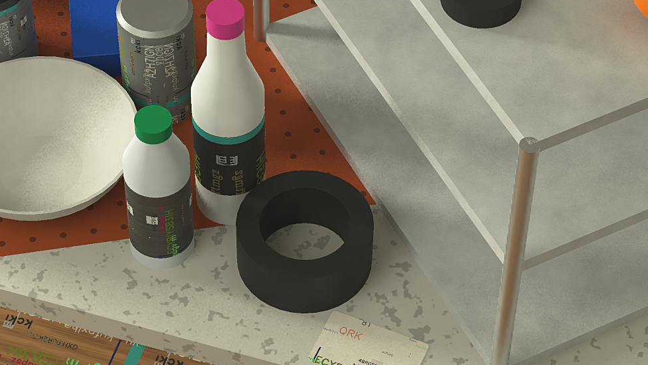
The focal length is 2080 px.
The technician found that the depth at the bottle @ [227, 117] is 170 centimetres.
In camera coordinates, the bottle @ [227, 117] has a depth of 170 centimetres.
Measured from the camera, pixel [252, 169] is 176 centimetres away.
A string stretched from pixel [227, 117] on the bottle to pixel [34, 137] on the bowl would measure 24 centimetres.
